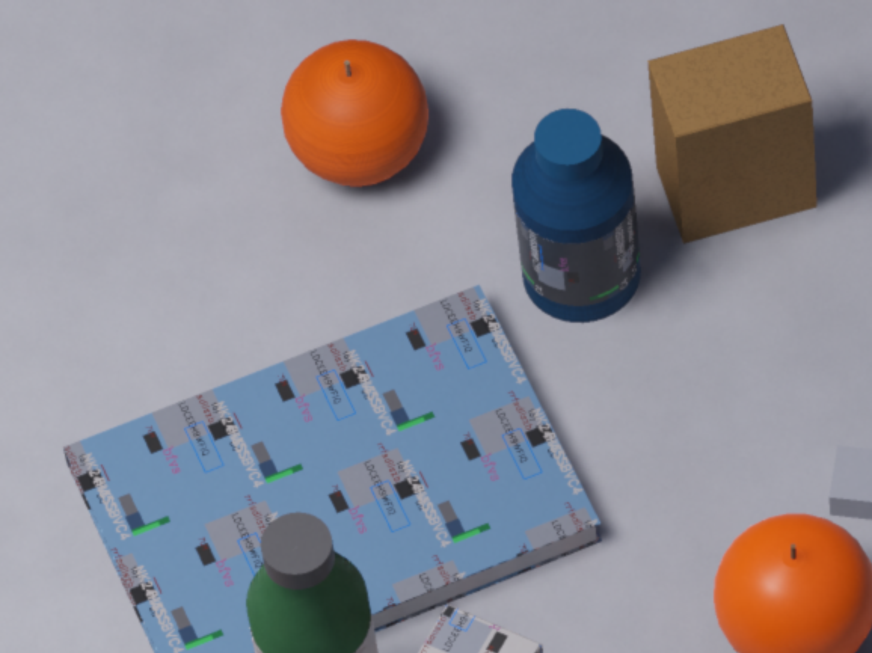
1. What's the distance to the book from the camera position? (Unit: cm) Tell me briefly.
It's roughly 289 centimetres from the lens.
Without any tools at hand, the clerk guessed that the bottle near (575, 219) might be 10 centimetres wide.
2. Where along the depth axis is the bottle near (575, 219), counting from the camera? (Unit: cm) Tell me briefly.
Looks like 287 centimetres.
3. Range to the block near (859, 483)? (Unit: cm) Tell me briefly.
Maybe 288 centimetres.
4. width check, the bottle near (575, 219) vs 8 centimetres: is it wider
no
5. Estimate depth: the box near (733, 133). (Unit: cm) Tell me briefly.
Approximately 289 centimetres.
